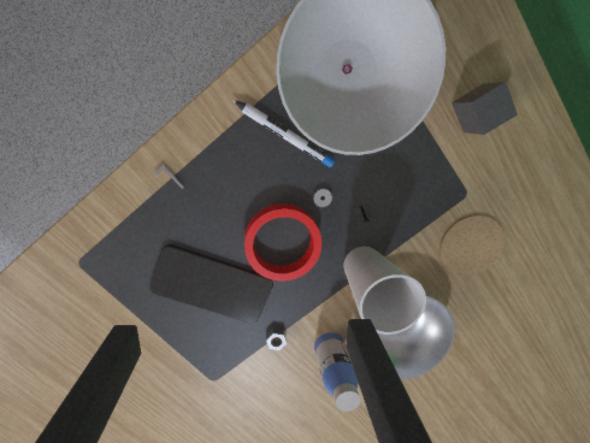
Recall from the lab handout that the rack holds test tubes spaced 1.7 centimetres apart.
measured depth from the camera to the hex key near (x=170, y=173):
40.7 centimetres
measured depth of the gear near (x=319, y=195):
43.7 centimetres
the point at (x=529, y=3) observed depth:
67.2 centimetres
